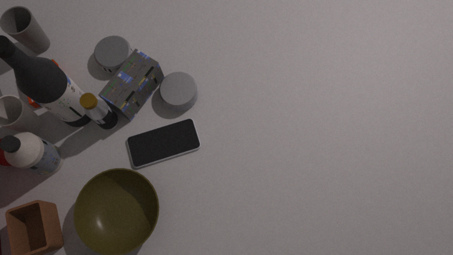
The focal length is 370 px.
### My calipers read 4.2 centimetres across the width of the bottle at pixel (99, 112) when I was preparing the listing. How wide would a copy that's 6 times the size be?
That would be 25.2 centimetres.

